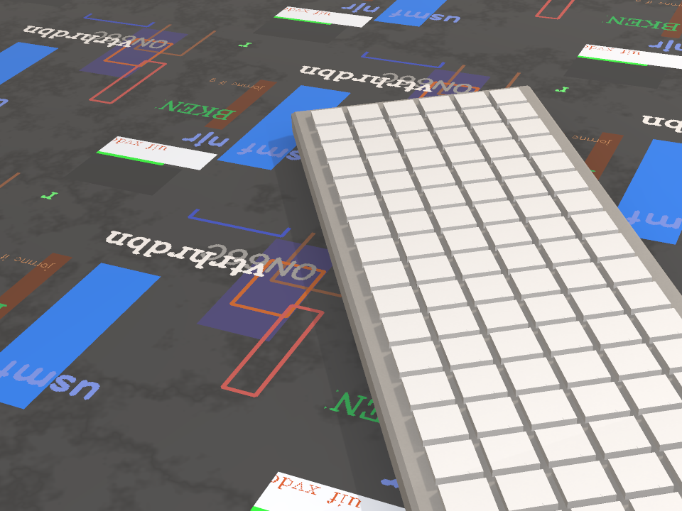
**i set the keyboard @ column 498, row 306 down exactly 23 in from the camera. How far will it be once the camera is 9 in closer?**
14 in

